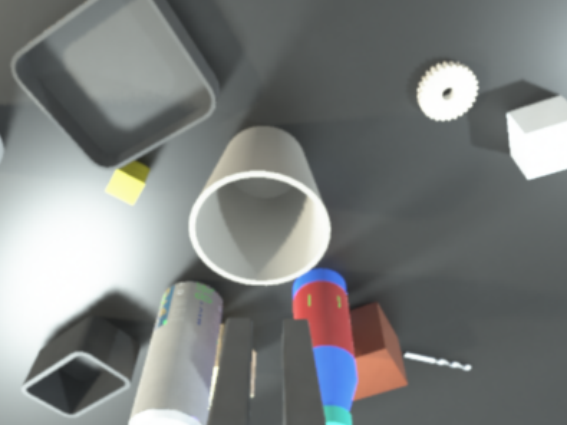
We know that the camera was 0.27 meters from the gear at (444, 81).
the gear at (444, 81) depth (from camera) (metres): 0.27
